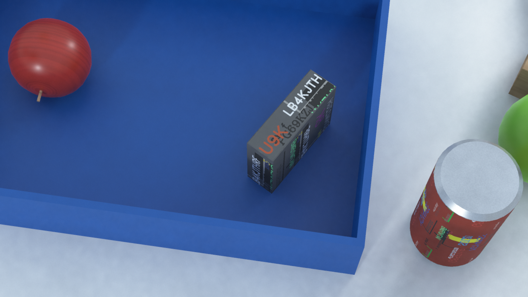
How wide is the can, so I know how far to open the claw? Around 6.5 cm.
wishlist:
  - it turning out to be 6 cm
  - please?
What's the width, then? Around 6.5 cm.
